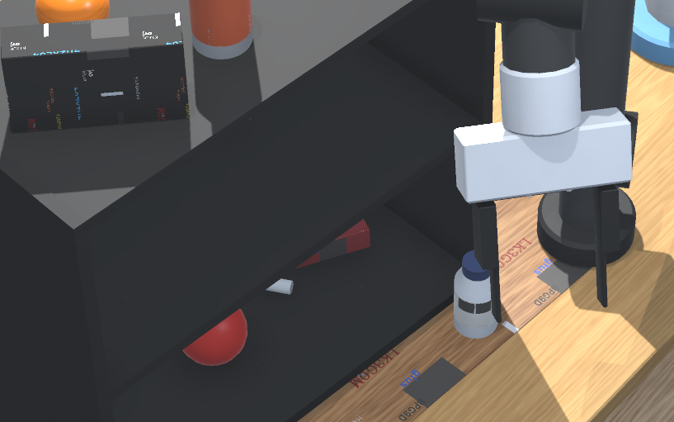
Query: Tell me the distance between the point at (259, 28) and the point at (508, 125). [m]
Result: I get 0.27 m.
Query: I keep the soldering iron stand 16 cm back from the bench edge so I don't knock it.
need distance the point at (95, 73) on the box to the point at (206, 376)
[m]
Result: About 0.51 m, straight-line.
